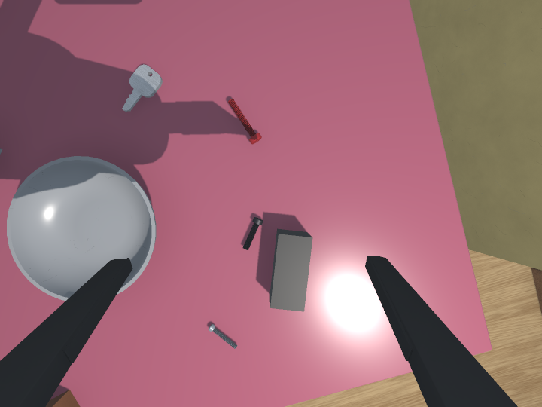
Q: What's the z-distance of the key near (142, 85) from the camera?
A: 244 millimeters
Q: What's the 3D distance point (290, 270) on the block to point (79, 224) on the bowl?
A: 194 millimeters
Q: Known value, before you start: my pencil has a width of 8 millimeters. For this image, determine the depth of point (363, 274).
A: 257 millimeters
